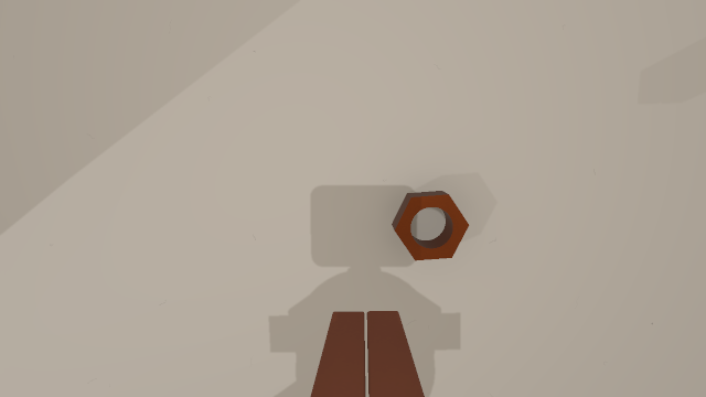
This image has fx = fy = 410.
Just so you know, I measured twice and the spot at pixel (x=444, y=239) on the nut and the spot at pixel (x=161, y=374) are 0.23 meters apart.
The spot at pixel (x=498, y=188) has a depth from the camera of 0.289 meters.
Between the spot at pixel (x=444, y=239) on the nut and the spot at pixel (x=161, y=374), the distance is 0.23 meters.
